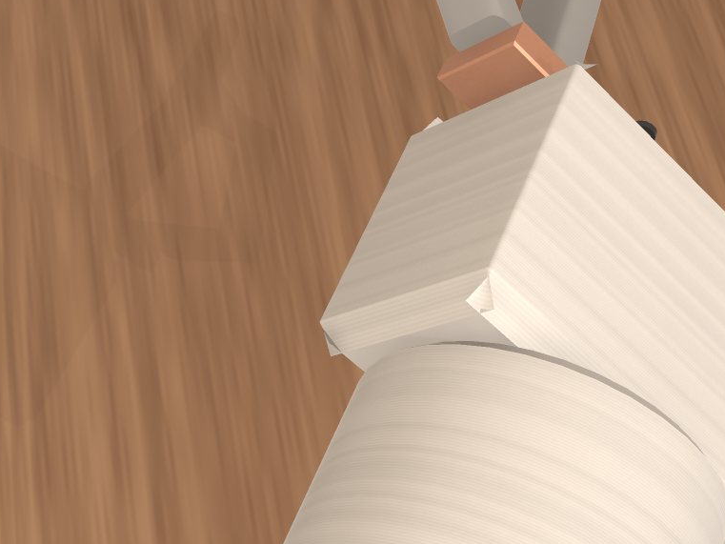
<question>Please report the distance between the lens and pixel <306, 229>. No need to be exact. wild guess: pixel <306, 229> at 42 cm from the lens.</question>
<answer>Looks like 57 cm.</answer>
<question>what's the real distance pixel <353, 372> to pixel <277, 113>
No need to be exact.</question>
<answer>It comes to 11 cm.</answer>
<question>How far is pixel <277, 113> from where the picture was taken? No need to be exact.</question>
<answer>The camera is 60 cm from pixel <277, 113>.</answer>
